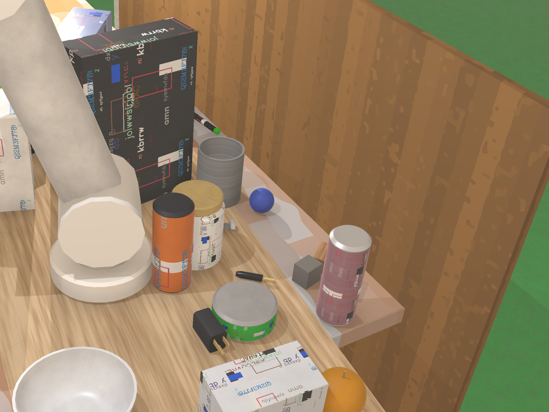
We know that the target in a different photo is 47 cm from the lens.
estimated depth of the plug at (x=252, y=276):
101 cm
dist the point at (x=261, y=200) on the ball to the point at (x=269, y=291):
21 cm
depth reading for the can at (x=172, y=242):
92 cm
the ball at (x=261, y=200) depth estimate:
112 cm
